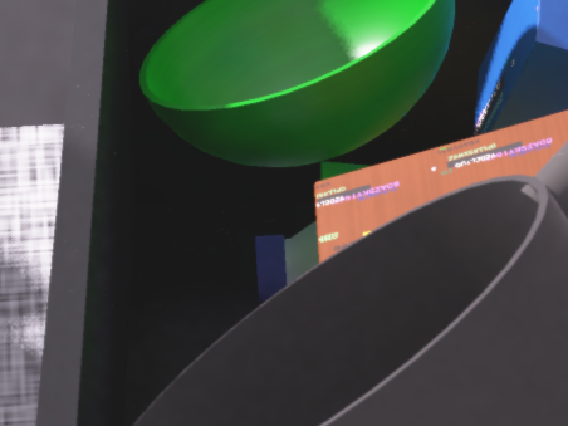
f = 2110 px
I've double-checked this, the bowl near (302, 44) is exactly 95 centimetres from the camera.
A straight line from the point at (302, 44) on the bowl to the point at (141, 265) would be 16 centimetres long.
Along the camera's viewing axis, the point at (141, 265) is 104 centimetres out.
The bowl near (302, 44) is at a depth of 95 centimetres.
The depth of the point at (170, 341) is 100 centimetres.
